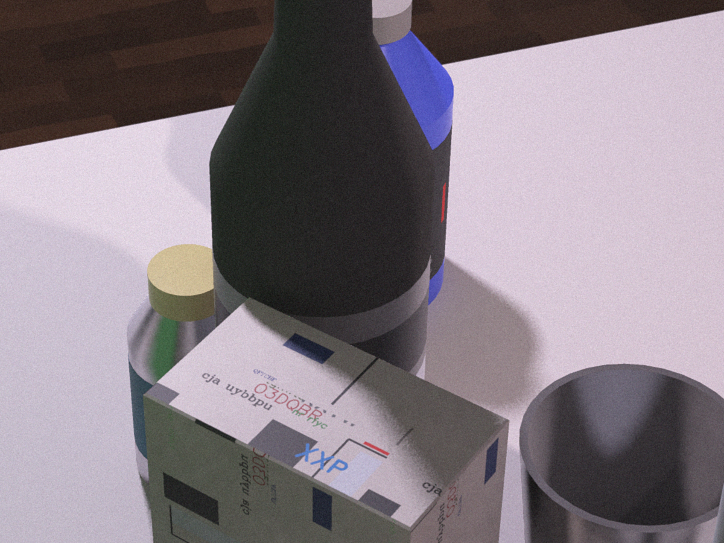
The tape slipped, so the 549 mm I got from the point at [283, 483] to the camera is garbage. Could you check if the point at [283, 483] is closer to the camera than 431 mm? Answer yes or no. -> No.
